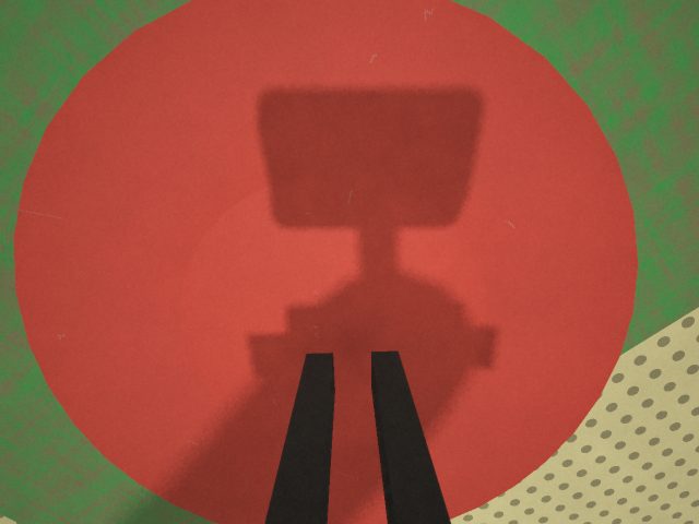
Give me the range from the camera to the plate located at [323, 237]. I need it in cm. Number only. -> 9.4
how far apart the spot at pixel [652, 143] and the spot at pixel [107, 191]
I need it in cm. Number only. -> 18.4
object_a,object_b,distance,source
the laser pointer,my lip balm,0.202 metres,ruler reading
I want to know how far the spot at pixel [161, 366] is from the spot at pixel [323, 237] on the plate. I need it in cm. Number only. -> 8.5
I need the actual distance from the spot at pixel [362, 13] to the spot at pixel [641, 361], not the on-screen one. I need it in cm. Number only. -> 17.8
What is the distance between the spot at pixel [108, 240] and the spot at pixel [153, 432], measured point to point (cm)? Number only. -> 8.2
